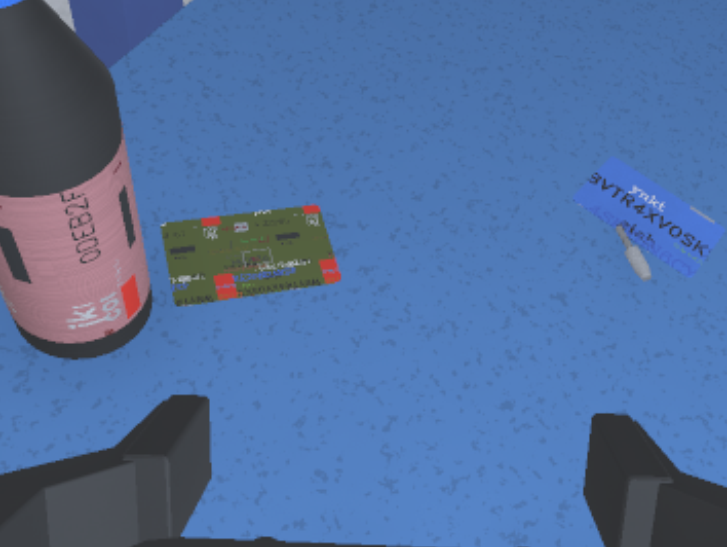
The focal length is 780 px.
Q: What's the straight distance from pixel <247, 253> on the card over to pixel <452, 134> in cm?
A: 16 cm.
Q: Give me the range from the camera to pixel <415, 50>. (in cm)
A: 54 cm.
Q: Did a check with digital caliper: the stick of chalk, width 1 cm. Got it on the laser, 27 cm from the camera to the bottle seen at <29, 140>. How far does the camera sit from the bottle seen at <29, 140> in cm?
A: 27 cm.
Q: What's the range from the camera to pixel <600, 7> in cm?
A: 61 cm.
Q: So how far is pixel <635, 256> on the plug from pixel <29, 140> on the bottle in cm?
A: 33 cm.
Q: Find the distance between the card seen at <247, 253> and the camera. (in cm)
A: 43 cm.
